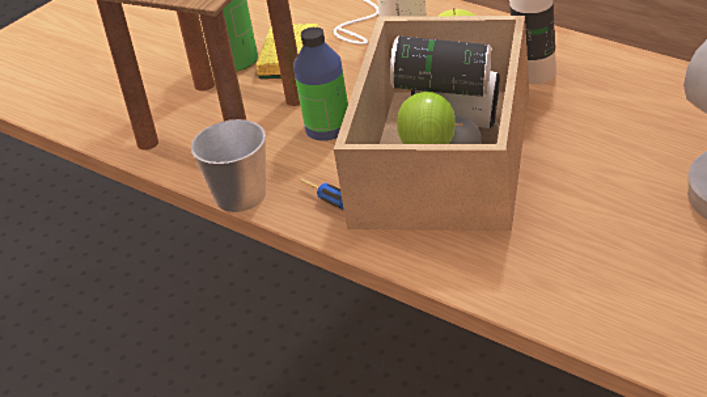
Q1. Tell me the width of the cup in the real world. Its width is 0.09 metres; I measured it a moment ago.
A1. 0.09 metres

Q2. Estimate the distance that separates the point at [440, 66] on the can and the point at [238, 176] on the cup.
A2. 0.32 metres

